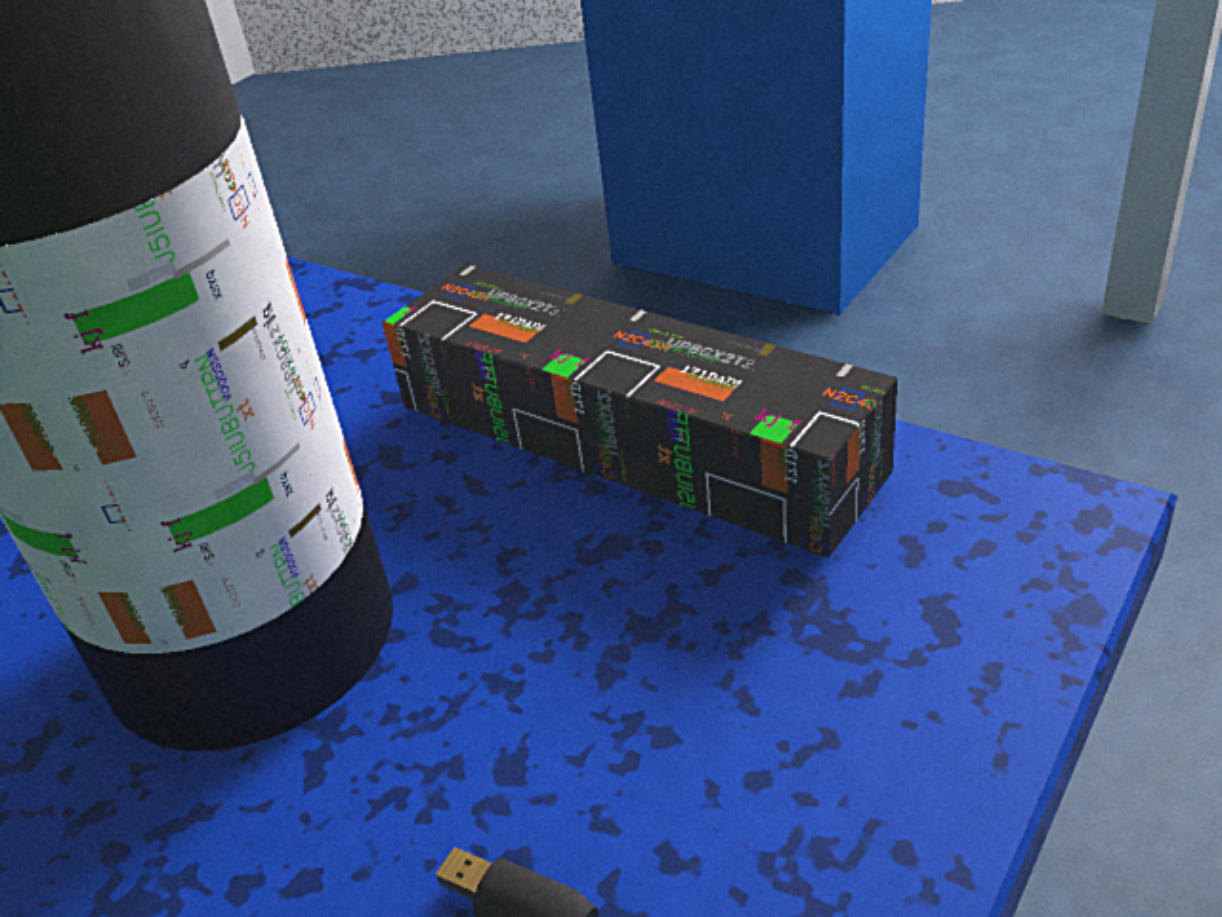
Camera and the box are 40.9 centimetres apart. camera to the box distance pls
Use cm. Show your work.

Depth ≈ 40.9 cm (as stated)
No estimate is needed, so the answer is 40.9 cm.
